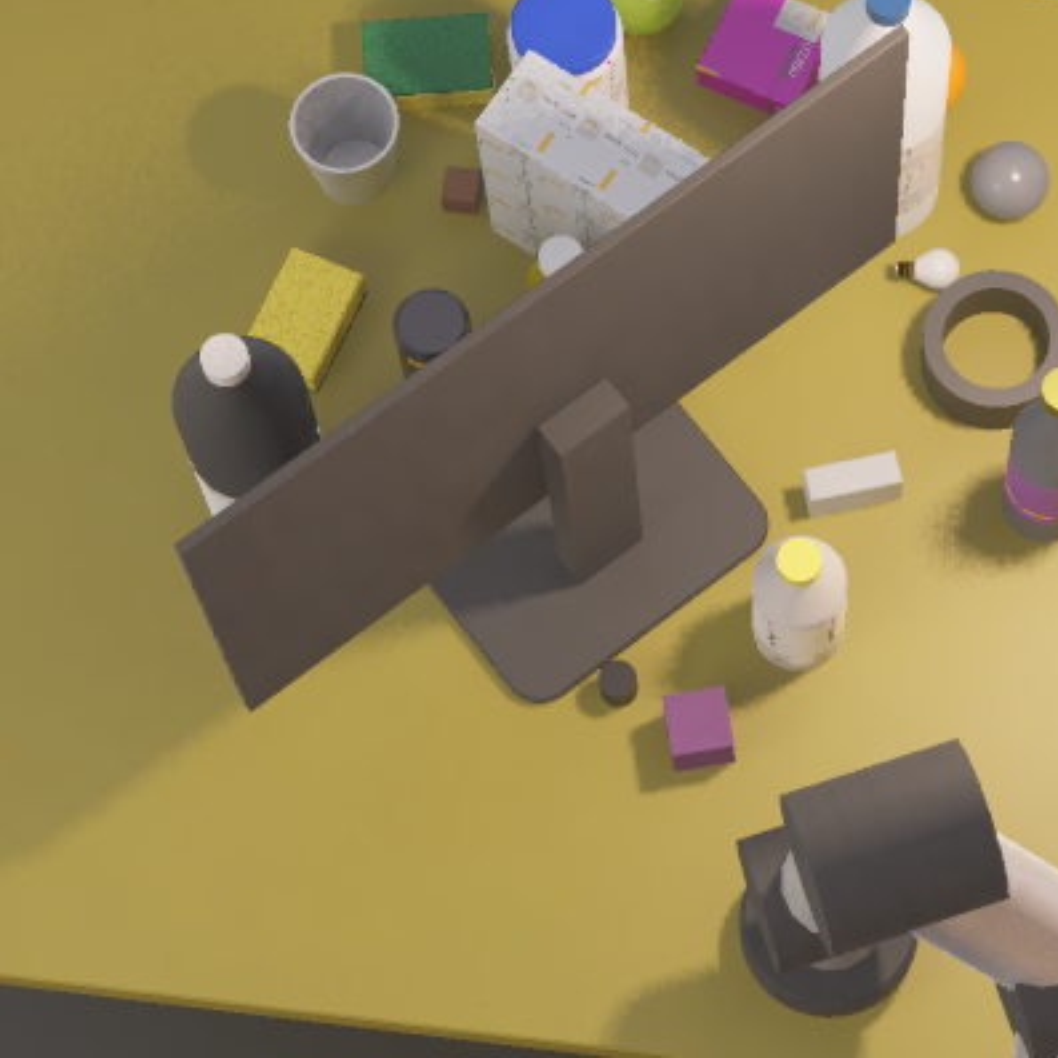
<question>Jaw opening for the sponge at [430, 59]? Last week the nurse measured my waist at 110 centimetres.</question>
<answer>9 centimetres</answer>
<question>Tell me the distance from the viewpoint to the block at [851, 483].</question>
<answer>288 centimetres</answer>
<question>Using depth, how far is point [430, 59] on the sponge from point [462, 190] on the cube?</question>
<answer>10 centimetres</answer>
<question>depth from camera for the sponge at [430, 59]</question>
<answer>299 centimetres</answer>
